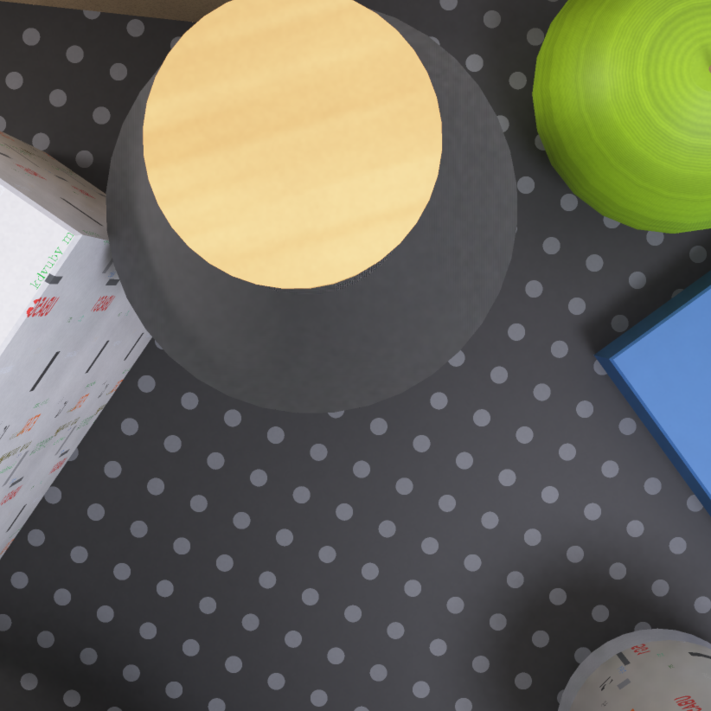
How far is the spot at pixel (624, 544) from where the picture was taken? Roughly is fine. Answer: 44 centimeters.
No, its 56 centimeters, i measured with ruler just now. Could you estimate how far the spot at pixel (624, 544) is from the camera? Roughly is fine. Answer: 56 centimeters.
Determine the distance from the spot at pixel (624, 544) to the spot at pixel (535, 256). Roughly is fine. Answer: 12 centimeters.
